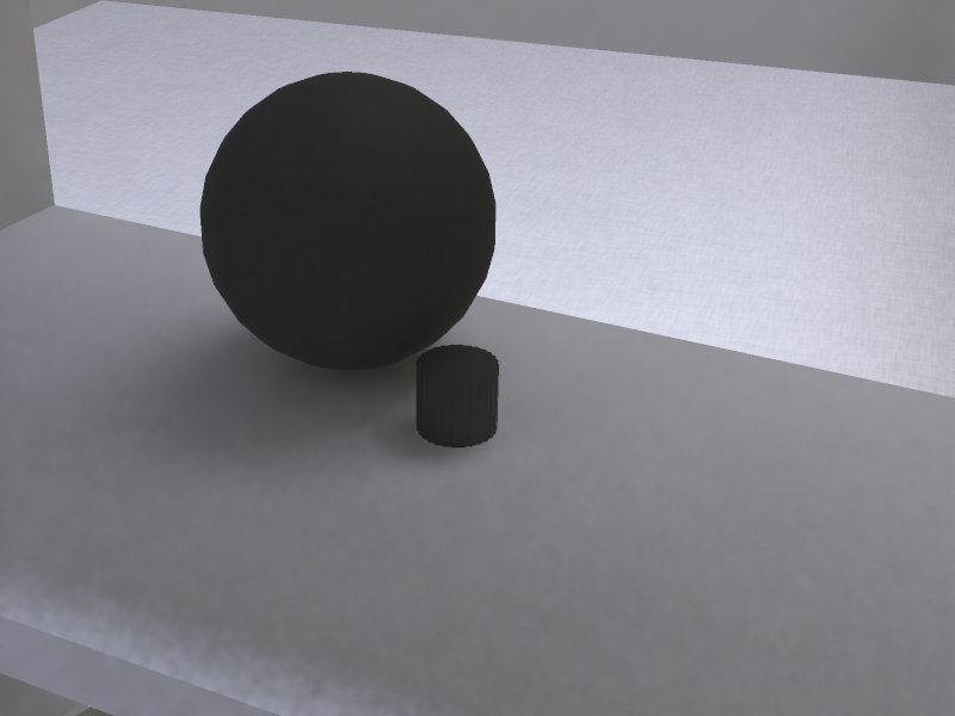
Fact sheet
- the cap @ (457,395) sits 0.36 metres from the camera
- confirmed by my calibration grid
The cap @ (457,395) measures 0.02 metres across.
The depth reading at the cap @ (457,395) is 0.36 metres.
